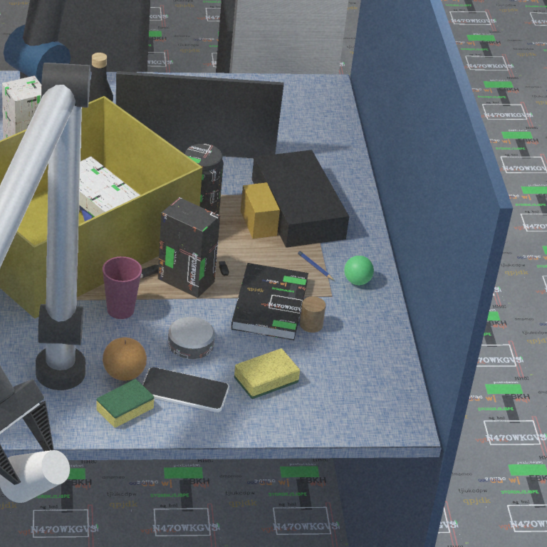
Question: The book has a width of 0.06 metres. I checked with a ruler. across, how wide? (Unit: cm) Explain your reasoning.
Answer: True span = 6.0 cm (your figure)
No estimate is needed, so the answer is 6.0 cm.
